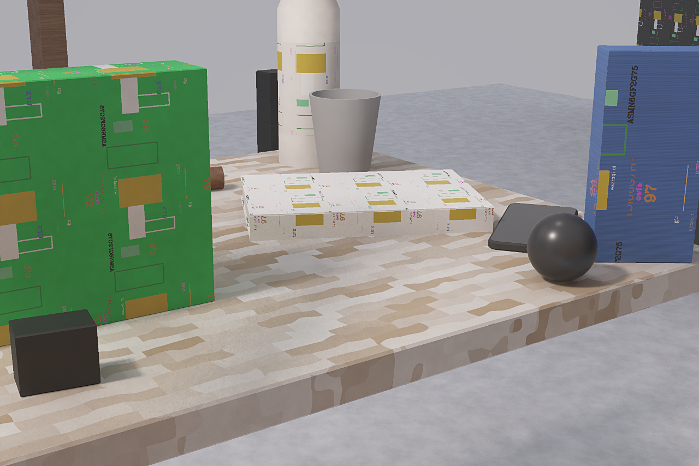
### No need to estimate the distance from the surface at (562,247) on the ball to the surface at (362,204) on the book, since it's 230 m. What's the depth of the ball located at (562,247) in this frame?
790 mm

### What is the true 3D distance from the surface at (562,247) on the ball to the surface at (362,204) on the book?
I think there's been a mix-up: it looks like 230 mm, not 230 m.

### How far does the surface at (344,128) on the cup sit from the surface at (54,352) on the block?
577 mm

